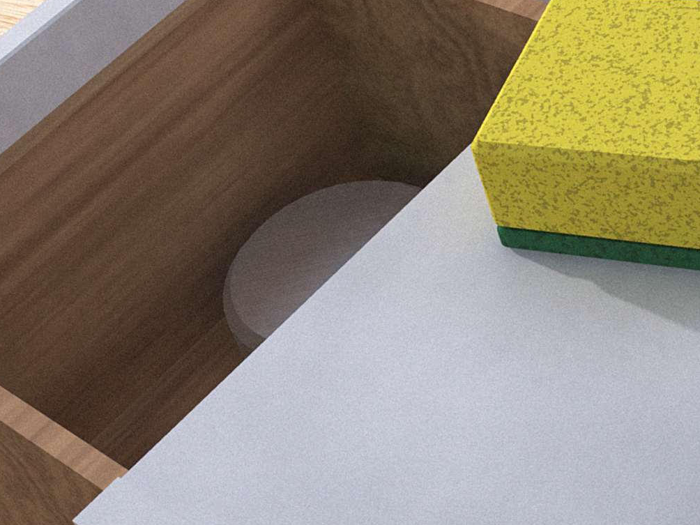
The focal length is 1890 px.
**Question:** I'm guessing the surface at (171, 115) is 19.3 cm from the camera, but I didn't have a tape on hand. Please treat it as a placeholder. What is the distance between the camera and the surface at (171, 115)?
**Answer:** It's roughly 62.9 cm from the lens.

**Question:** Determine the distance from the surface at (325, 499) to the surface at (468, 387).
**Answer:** The distance is about 4 cm.

